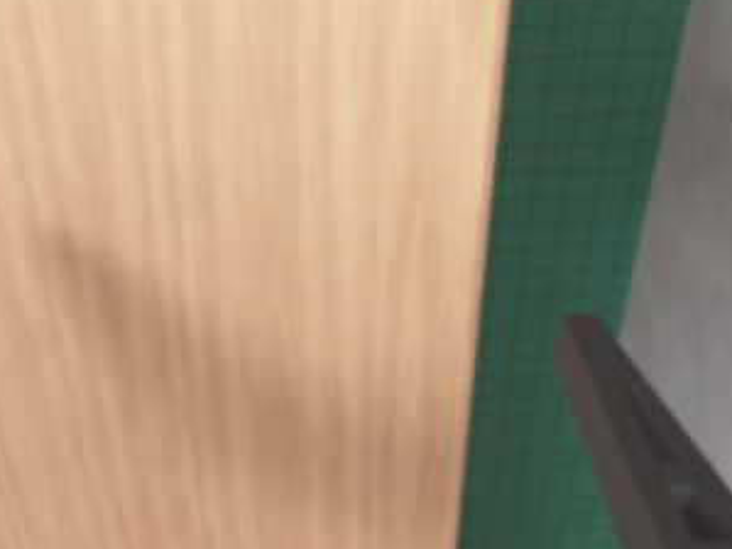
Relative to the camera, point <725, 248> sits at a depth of 88.6 centimeters.
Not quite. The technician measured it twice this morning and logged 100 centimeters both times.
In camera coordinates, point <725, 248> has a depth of 100 centimeters.
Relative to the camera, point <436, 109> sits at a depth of 18 centimeters.
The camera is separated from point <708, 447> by 107.5 centimeters.
